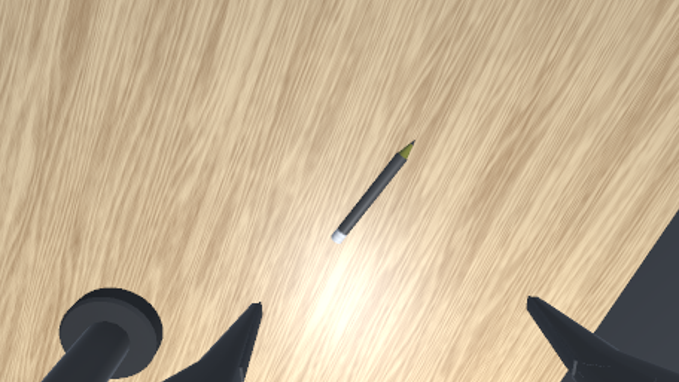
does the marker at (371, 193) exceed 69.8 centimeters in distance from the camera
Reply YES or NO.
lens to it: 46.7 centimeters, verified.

NO

